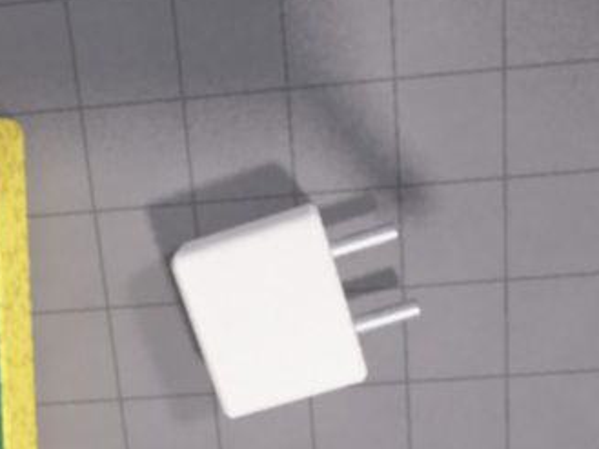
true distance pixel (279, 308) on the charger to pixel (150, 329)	41 mm
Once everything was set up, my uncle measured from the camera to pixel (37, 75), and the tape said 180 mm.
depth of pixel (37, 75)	180 mm
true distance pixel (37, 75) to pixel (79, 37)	13 mm
